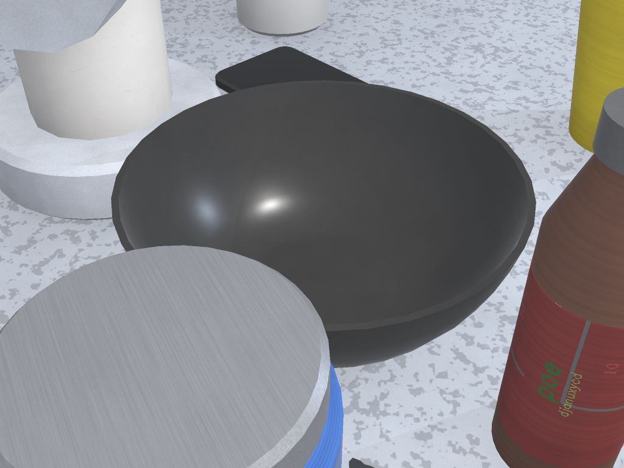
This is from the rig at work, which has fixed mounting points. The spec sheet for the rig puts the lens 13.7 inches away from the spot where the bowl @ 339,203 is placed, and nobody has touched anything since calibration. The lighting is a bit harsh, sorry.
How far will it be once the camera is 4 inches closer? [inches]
9.7 inches
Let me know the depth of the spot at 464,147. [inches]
12.6 inches
